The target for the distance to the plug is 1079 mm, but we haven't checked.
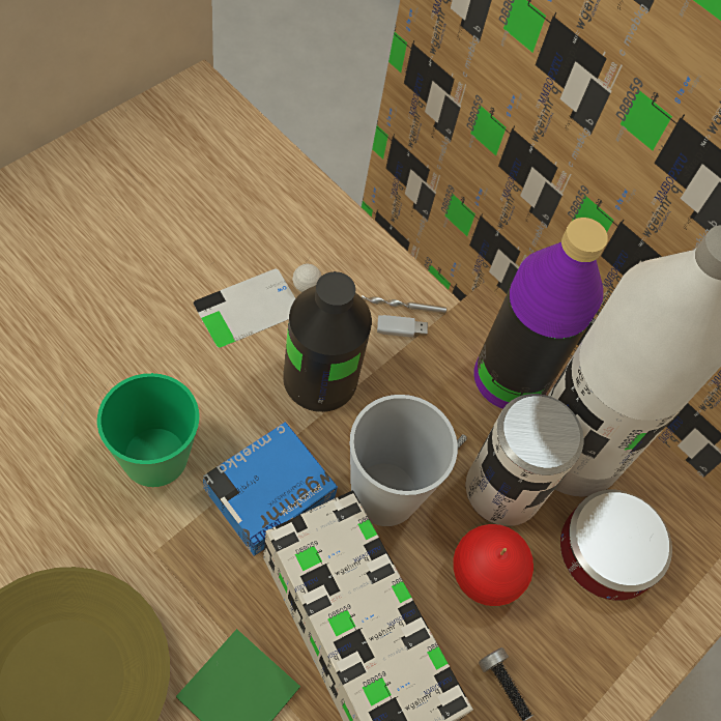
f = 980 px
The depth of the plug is 891 mm.
